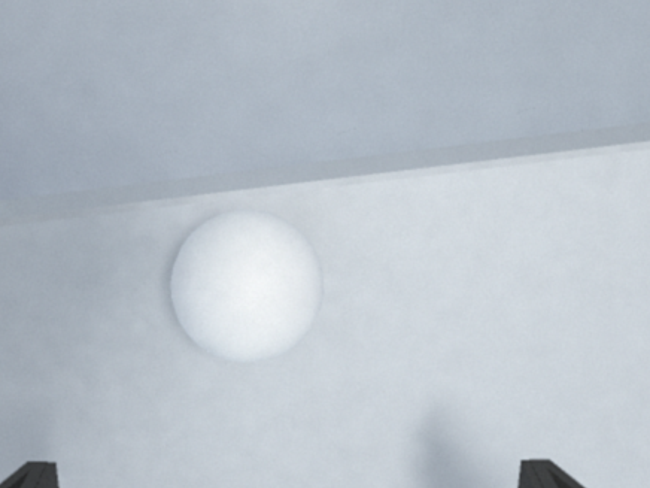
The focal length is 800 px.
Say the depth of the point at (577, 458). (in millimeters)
272 mm

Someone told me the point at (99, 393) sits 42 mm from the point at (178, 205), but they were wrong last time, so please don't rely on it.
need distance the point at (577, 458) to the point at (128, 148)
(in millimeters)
715 mm

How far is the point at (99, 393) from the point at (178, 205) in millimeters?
69 mm

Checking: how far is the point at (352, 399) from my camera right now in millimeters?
260 mm

